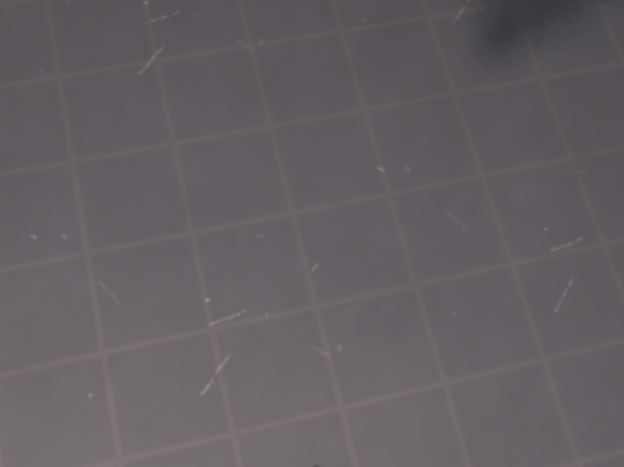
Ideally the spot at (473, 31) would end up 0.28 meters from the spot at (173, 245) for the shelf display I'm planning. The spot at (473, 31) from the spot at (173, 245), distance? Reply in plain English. Around 0.217 meters.
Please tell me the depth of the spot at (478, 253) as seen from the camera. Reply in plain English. It's 0.427 meters away.
